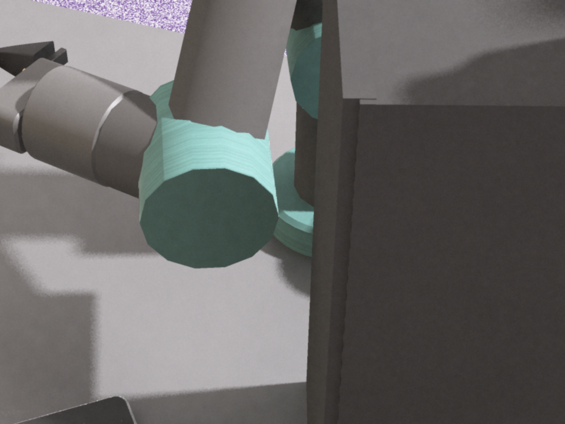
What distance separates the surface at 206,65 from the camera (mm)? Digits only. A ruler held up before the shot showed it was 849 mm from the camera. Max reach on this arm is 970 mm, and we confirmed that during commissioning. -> 849
